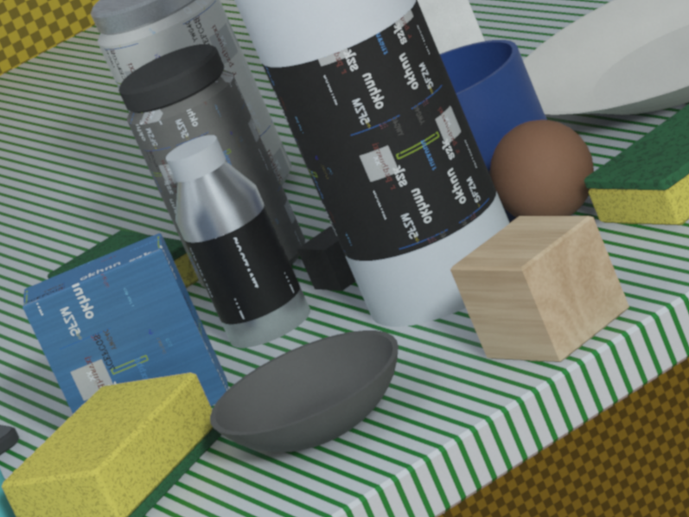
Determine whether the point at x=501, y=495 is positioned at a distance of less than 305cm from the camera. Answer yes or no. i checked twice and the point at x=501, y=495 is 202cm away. yes
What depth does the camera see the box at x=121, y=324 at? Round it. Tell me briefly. 118cm.
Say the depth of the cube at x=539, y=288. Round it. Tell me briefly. 109cm from the camera.
